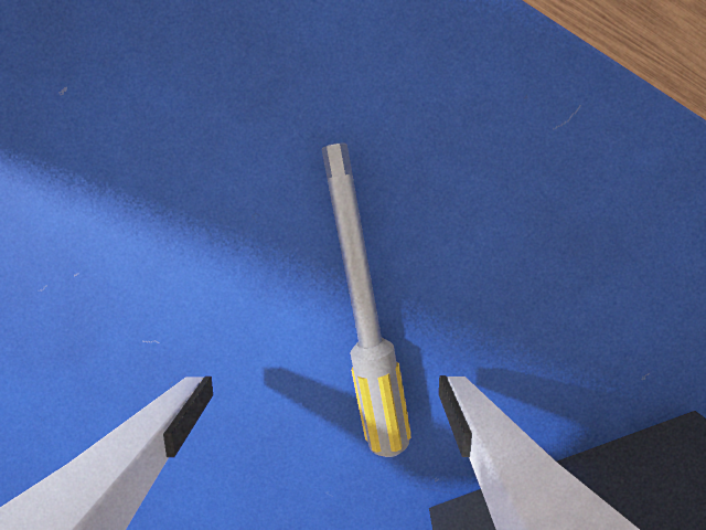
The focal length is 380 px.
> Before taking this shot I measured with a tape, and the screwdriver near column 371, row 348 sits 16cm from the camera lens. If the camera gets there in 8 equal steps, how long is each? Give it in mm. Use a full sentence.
It works out to 20 mm.
